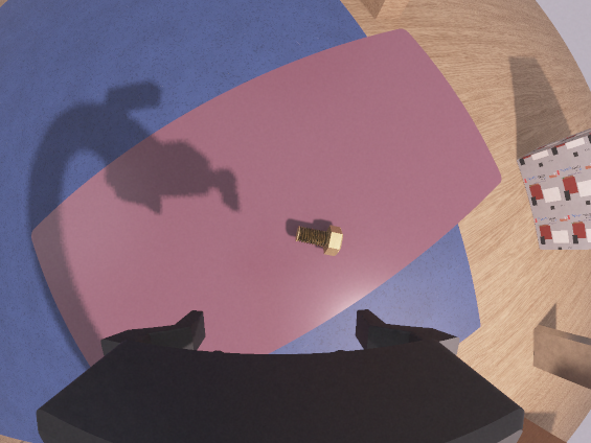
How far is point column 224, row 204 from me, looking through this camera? 26 centimetres
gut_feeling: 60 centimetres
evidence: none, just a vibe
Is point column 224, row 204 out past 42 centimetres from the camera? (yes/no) No
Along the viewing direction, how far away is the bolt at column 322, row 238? 24 centimetres
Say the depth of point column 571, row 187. 84 centimetres
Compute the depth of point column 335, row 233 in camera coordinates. 24 centimetres
